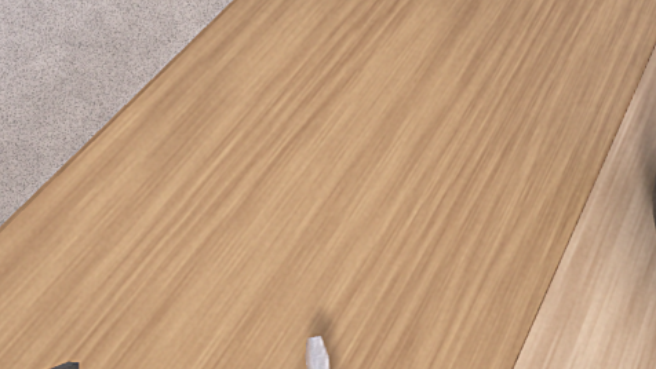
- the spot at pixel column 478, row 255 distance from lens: 0.28 meters
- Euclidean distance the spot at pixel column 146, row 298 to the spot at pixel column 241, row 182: 0.06 meters
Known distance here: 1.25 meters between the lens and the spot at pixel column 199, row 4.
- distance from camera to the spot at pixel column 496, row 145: 0.3 meters
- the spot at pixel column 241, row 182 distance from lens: 0.24 meters
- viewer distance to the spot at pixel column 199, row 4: 1.25 meters
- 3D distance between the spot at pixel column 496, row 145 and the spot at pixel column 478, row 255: 0.06 meters
